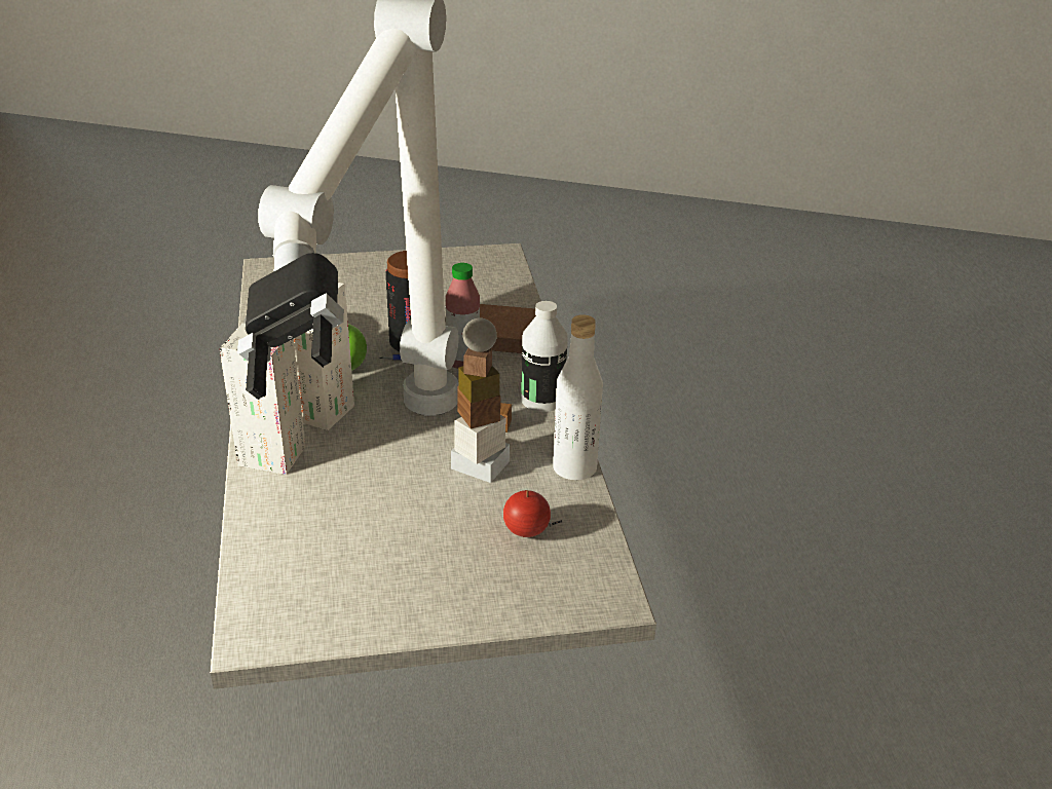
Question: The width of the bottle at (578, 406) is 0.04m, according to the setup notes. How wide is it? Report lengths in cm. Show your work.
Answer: Physical size = 4.0 cm (as stated)
No estimate is needed, so the answer is 4.0 cm.
